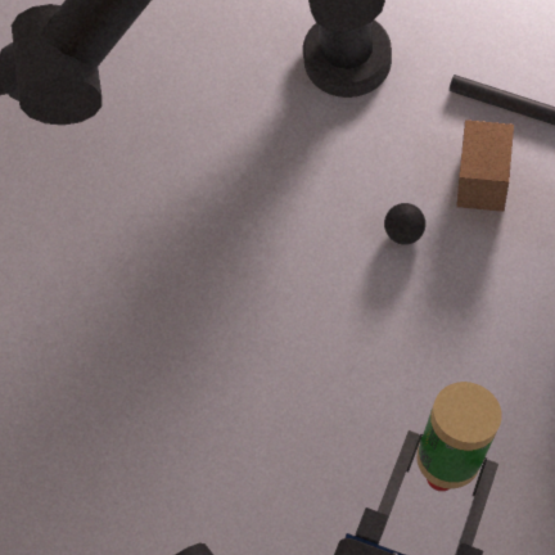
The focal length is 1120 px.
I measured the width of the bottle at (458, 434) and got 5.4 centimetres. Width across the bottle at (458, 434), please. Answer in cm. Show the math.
Real size = 5.4 cm (given)
So the width is 5.4 cm.
